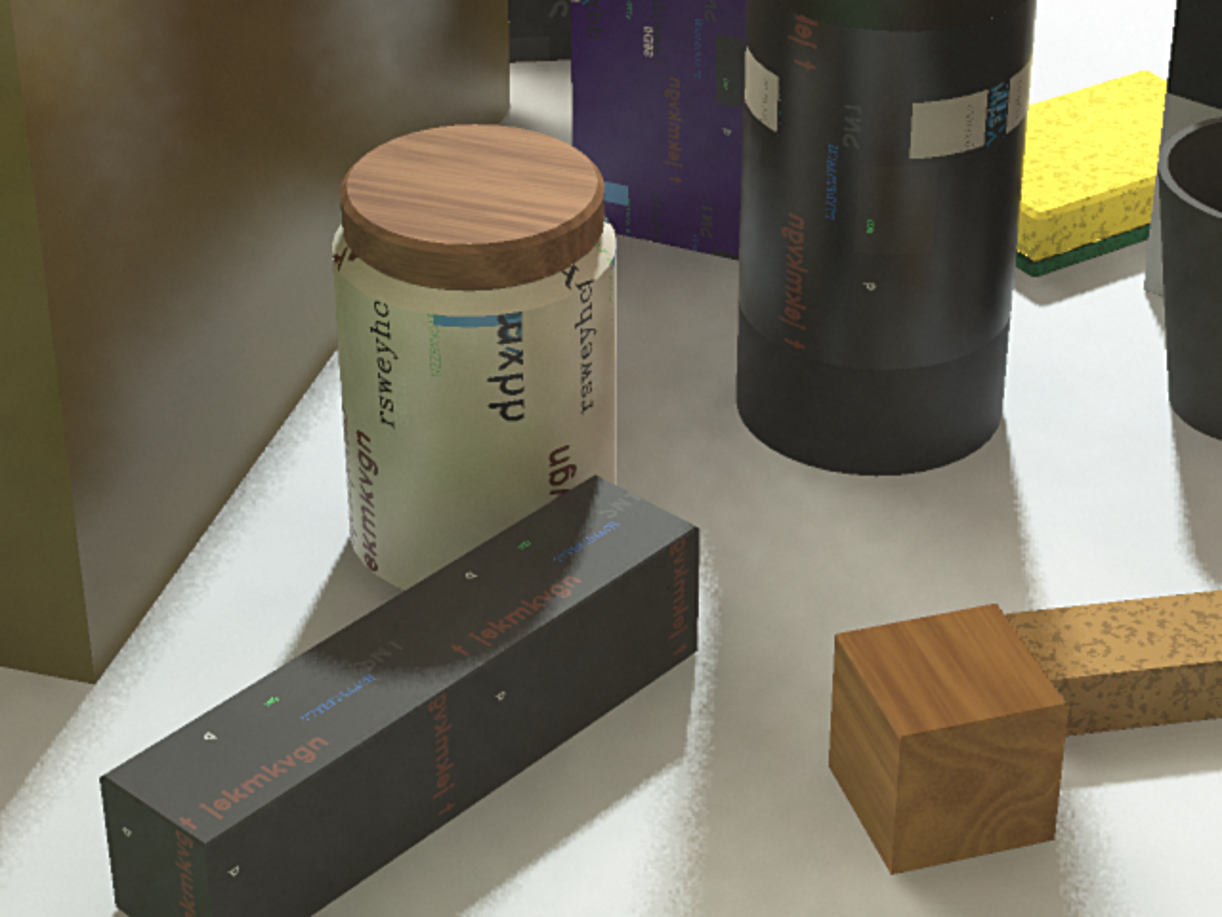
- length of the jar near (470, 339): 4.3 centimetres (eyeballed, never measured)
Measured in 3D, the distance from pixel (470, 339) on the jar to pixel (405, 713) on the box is 11.5 centimetres.
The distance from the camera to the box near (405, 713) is 76.7 centimetres.
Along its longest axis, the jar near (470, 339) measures 12.1 centimetres.
